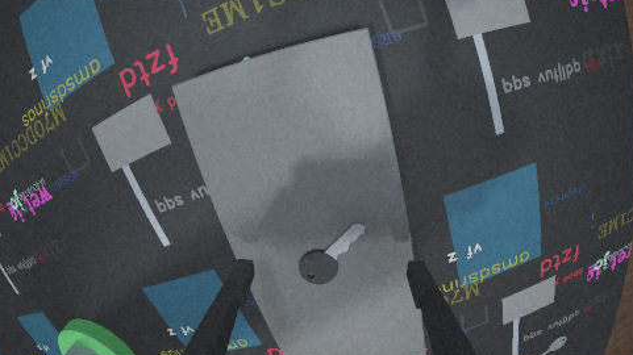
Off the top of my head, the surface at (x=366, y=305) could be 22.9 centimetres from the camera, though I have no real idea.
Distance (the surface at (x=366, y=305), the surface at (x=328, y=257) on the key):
4.5 centimetres
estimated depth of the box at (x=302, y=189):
16.7 centimetres
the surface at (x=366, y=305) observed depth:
19.2 centimetres
